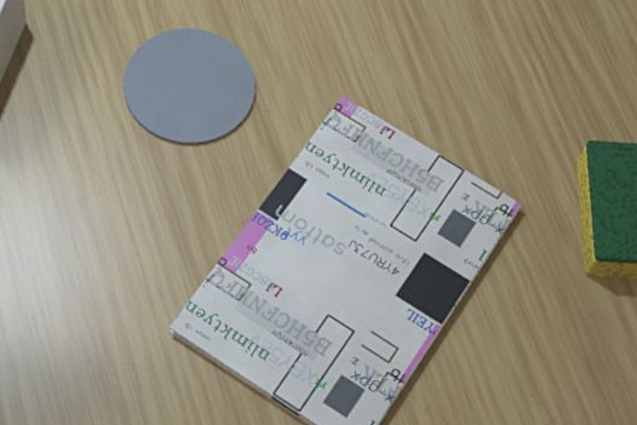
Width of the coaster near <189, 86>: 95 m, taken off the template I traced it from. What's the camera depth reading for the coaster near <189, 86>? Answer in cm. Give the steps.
95 m can't be right, so I'll go by the picture.
True size ≈ 9.5 cm
Endpoints: (124, 86), (254, 86)
Size in the image = 254 - 124 = 130 px
Focal length ≈ 1560 px
Depth = focal length * true size / size in the image = 1560 * 9.5 / 130 = 114.0 cm
